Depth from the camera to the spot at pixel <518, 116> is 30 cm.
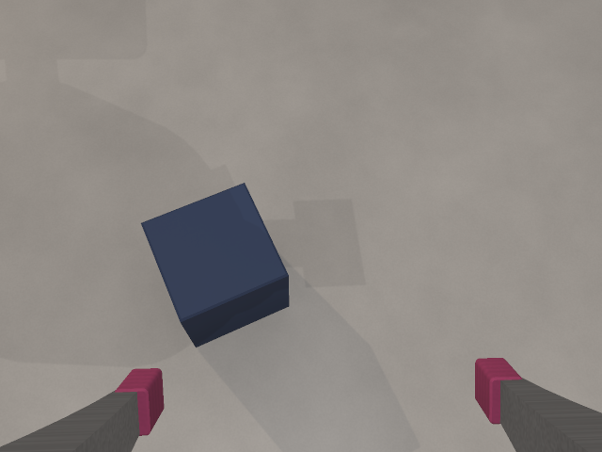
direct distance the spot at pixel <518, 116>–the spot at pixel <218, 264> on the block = 16.6 cm
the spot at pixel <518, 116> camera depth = 30 cm
